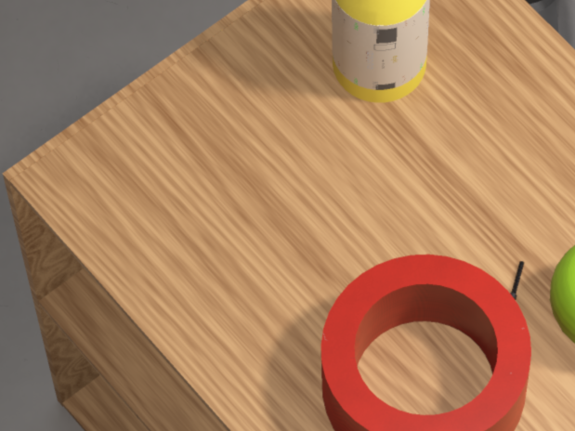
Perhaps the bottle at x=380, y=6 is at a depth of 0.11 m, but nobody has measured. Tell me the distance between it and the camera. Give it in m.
1.47 m.
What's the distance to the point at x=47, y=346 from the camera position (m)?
1.75 m.
